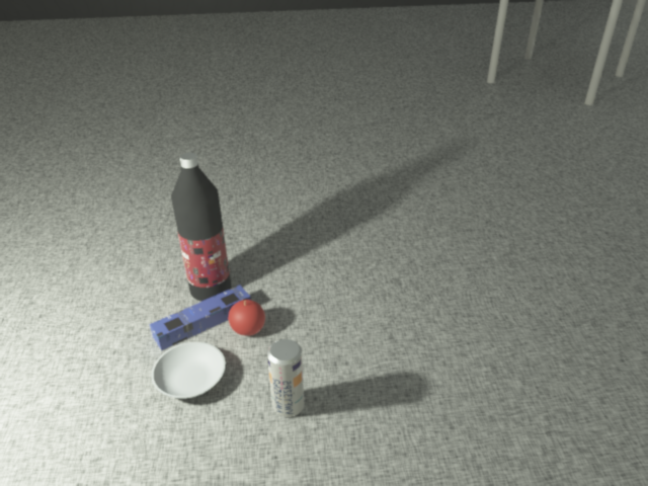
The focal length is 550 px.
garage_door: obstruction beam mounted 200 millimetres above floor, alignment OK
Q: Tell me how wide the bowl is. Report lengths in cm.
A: about 12.2 centimeters
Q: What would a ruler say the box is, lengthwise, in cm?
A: about 19.5 centimeters
